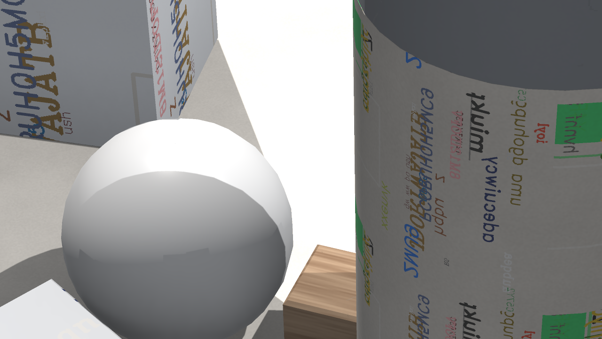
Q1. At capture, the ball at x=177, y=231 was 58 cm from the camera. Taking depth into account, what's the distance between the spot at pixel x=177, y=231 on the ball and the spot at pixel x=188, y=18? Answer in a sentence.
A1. I get 16.3 cm.

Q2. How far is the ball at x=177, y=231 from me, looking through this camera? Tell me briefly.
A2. 58 cm from the camera.

